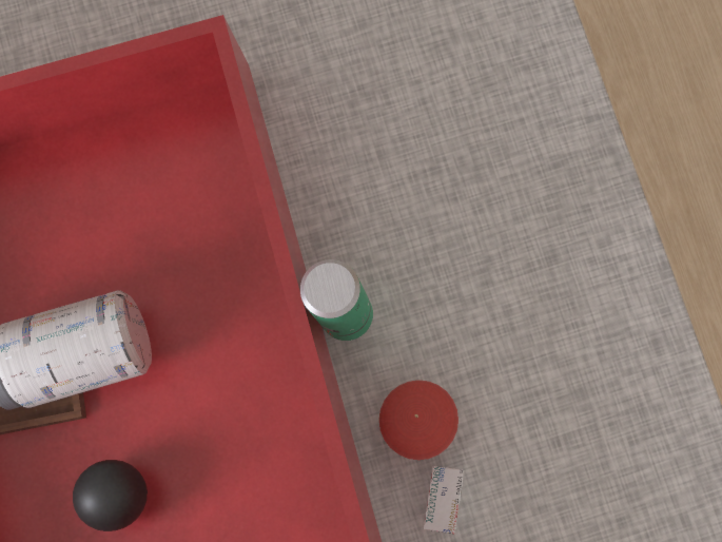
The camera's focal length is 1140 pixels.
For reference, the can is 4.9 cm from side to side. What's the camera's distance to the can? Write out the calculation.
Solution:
True span = 4.9 cm (as stated)
Opposite edges: (312, 312), (362, 287)
Apparent span = √((362 - 312)² + (312 - 287)²) = 56 px
Distance = focal length × true span / apparent span = 1140 × 4.9 / 56 = 99.8 cm
